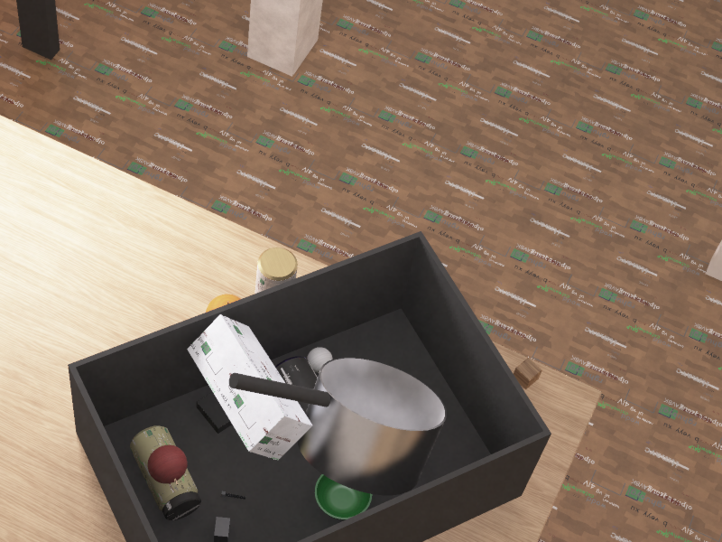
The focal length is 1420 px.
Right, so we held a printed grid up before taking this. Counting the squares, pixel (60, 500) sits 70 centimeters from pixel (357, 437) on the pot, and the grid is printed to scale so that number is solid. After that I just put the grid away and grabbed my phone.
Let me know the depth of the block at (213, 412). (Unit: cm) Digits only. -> 316
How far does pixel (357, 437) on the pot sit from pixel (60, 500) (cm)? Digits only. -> 70
